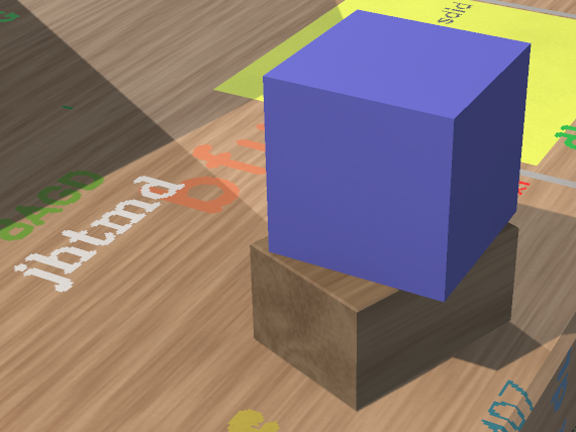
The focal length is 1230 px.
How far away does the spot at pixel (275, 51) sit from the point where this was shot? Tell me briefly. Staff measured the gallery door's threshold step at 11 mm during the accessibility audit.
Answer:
About 329 mm from the camera.
